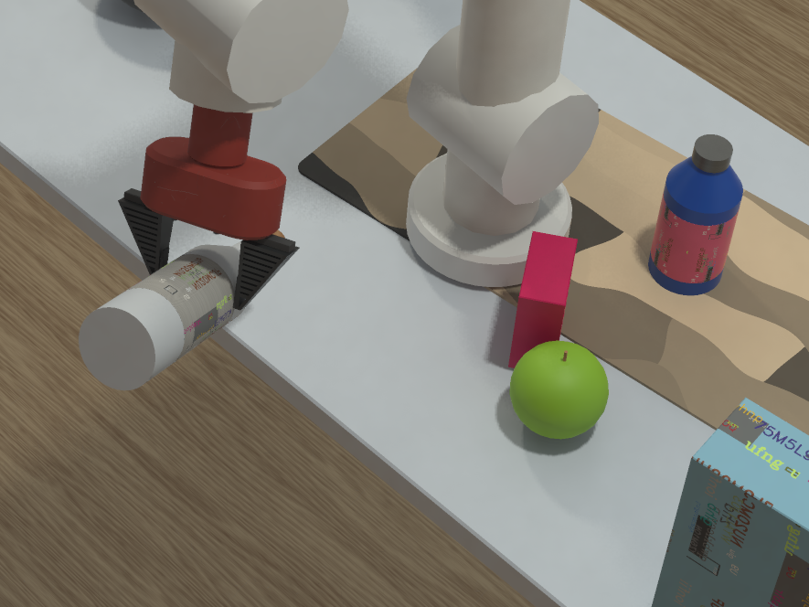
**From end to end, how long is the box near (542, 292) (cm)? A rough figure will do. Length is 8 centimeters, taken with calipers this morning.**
It's 8 centimeters long.

